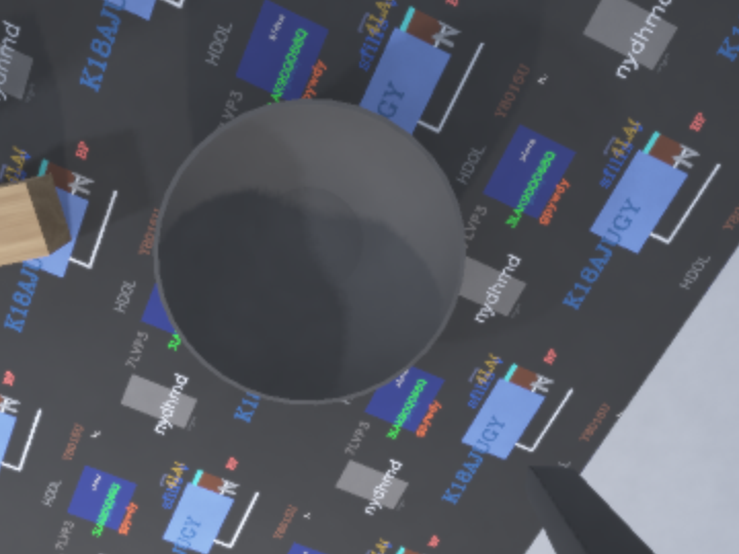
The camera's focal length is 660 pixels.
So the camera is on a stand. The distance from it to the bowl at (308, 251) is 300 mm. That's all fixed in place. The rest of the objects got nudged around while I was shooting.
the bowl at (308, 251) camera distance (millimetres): 300
